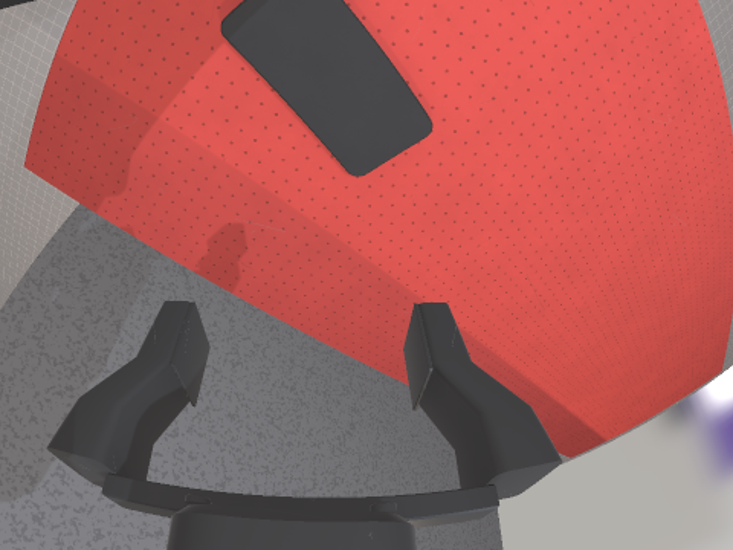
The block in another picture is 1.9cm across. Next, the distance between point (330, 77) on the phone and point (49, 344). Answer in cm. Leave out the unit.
51.9

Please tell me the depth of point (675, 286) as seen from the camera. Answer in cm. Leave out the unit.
40.3

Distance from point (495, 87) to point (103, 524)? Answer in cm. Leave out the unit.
63.1

